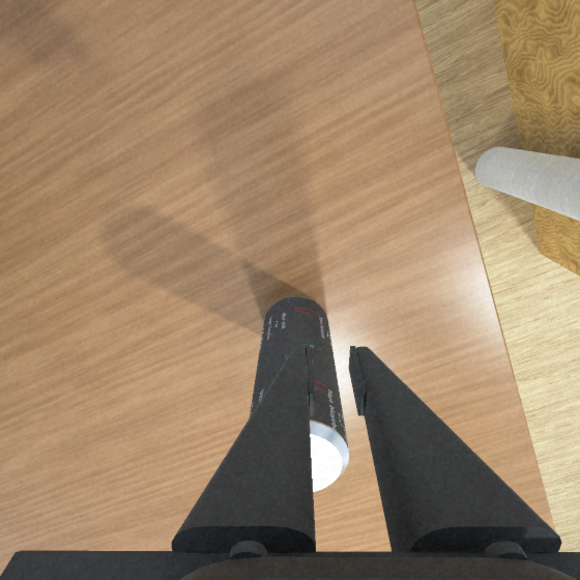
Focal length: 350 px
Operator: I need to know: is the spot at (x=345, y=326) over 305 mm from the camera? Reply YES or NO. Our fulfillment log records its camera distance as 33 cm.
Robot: YES
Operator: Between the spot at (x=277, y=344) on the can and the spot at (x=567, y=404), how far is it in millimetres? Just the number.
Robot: 1535
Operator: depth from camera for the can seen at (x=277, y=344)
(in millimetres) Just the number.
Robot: 252
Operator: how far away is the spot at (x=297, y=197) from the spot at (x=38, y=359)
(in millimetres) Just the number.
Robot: 305
